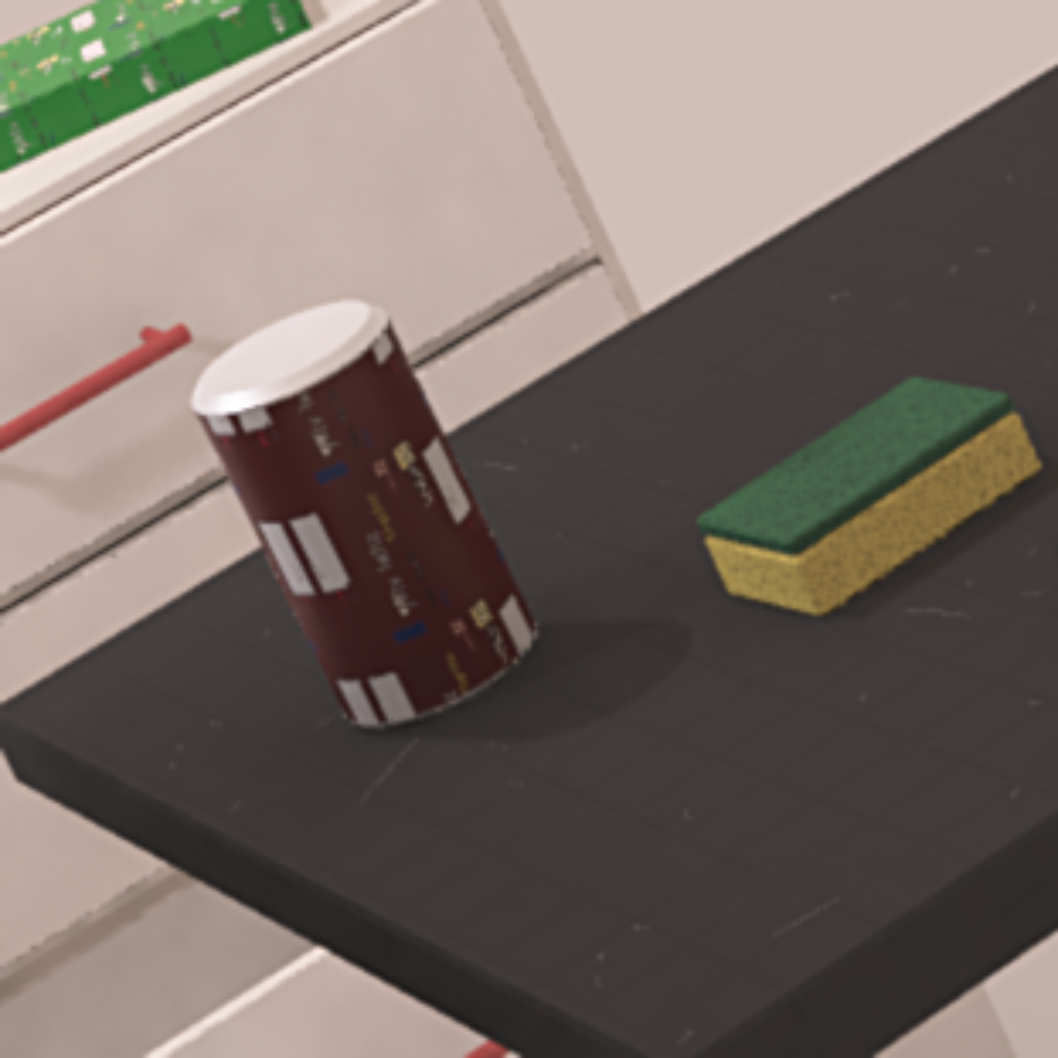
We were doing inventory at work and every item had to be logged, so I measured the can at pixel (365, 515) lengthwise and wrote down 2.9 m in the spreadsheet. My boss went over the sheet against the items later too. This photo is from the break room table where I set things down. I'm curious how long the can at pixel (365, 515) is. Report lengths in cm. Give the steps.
2.9 m can't be right, so I'll go by the picture.
Distance: about 172.5 cm
Endpoints: (273, 328), (461, 706)
Span in pixels = sqrt((461 - 273)^2 + (706 - 328)^2) = 422 px
Focal length: about 5550 px
Actual span = distance * span in pixels / focal length = 172.5 * 422 / 5550 = 13.1 cm
